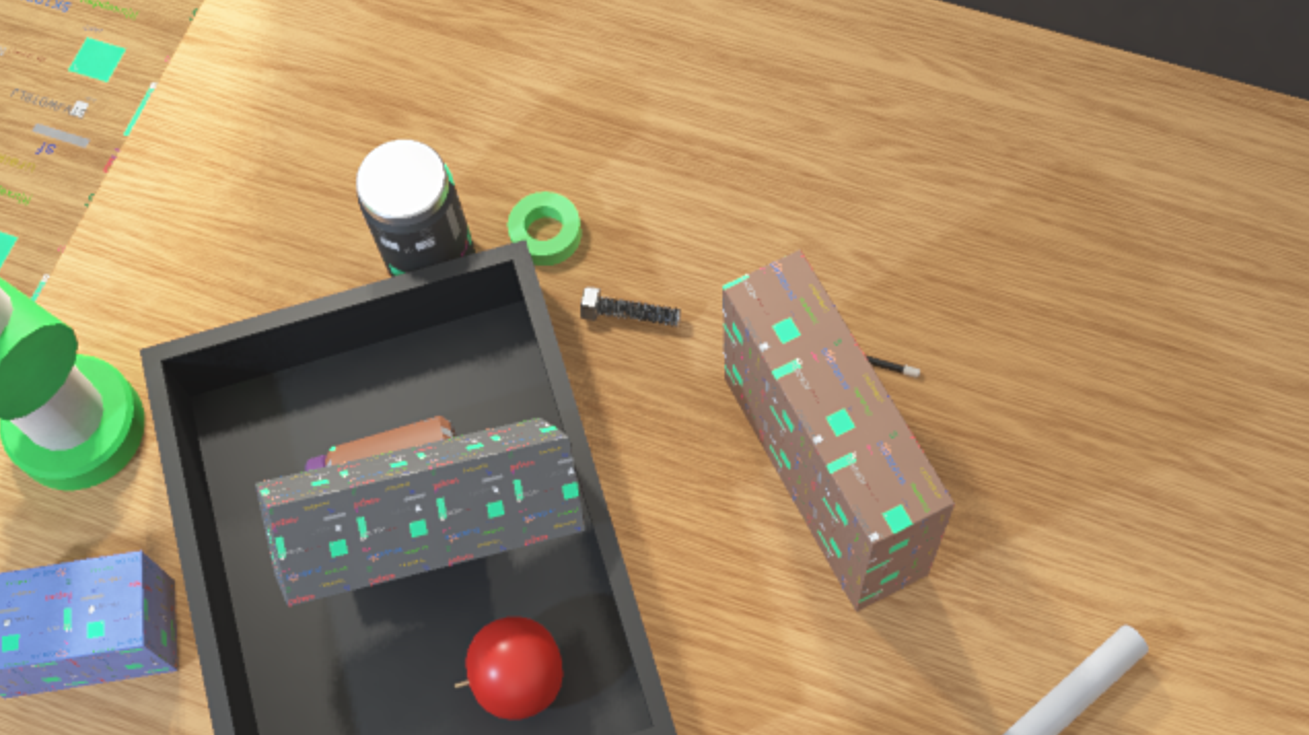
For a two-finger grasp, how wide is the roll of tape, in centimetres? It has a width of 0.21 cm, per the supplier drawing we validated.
About 6 cm, going by the photo. Is 0.21 cm a typo?
